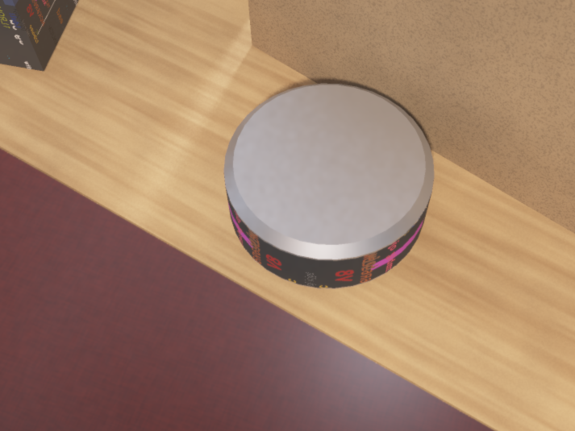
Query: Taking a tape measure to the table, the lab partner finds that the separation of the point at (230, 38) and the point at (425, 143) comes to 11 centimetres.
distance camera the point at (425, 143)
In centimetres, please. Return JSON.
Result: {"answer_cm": 27.5}
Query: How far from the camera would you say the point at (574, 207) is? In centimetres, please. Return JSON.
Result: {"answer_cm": 27.7}
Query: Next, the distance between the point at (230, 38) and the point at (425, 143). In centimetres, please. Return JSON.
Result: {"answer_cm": 11}
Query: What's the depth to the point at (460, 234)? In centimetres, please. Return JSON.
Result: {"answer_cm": 28.9}
